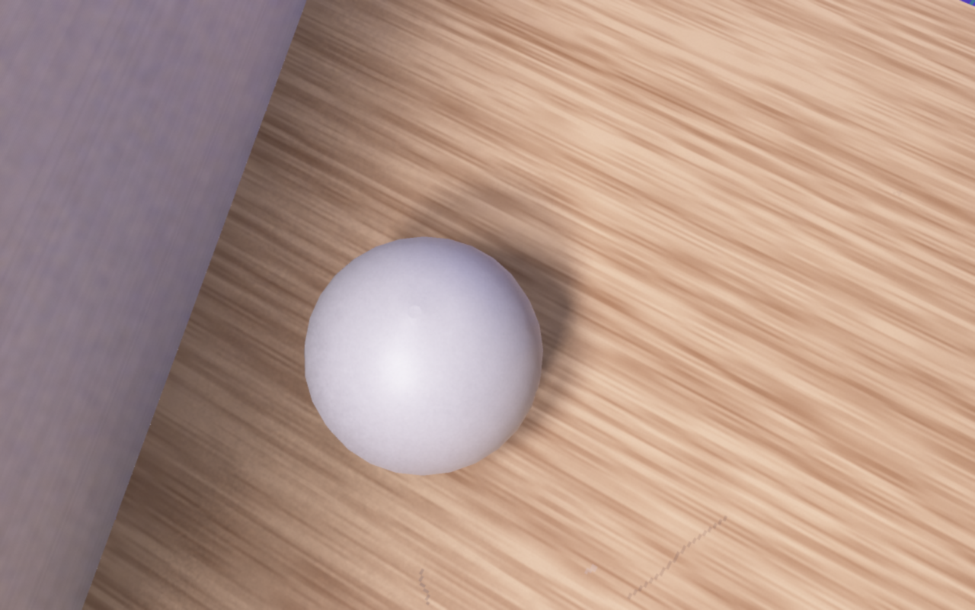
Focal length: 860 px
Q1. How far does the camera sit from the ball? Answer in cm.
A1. 17.8 centimeters

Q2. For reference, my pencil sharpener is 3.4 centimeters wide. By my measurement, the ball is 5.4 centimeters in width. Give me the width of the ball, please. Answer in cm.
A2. 5.4 centimeters

